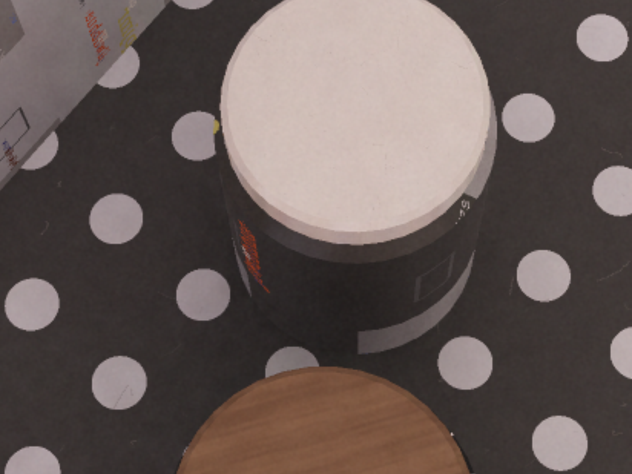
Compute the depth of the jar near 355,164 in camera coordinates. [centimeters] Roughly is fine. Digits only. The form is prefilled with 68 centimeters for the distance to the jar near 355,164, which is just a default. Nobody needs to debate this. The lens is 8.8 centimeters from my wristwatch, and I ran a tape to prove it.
49
